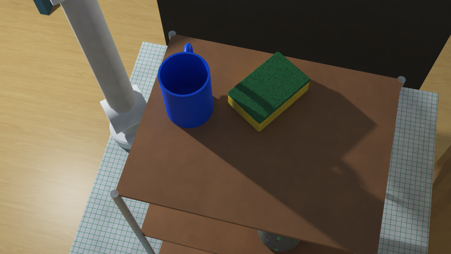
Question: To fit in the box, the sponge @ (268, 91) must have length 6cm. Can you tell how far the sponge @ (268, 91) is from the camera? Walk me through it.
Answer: Real size ≈ 11.2 cm
Edge pixels: (240, 114), (296, 66)
Apparent size = √((296 − 240)² + (114 − 66)²) = 74 px
Focal length ≈ 560 px
Depth = focal length × real size ÷ apparent size = 560 × 11.2 ÷ 74 = 84.8 cm
